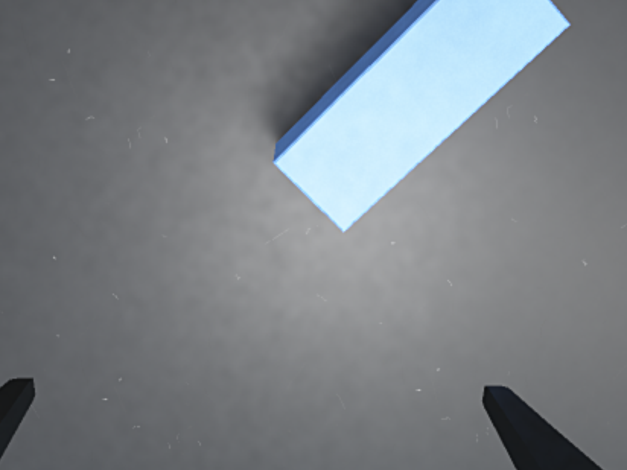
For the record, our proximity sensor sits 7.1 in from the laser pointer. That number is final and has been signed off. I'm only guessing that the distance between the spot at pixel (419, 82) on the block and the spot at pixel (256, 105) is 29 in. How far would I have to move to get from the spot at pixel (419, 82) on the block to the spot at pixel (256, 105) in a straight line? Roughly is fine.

Approximately 3 in

